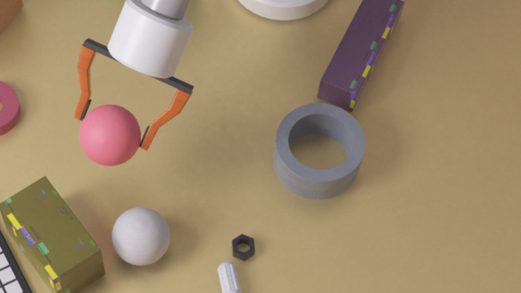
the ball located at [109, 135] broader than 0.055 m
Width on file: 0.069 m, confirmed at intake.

Yes

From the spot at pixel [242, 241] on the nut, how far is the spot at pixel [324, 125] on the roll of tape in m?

Straight line: 0.191 m.

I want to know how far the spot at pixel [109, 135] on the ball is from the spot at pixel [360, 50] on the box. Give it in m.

Straight line: 0.398 m.

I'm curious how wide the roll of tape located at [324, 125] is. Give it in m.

0.109 m

